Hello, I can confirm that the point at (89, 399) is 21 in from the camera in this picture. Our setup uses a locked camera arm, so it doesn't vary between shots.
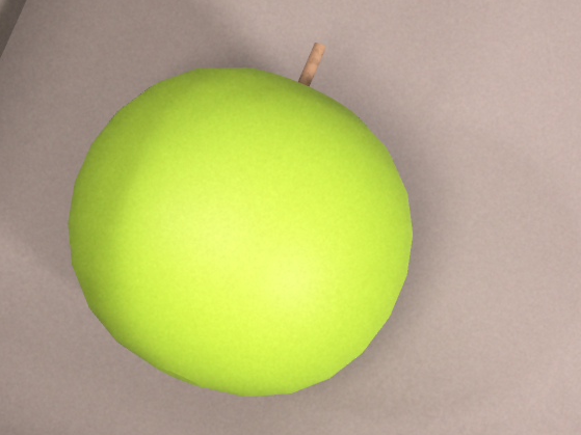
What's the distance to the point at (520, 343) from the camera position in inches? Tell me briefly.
The distance between the lens and the point at (520, 343) is 21.3 in.
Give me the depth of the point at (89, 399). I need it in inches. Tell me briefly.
Relative to the camera, the point at (89, 399) sits at a depth of 21 in.
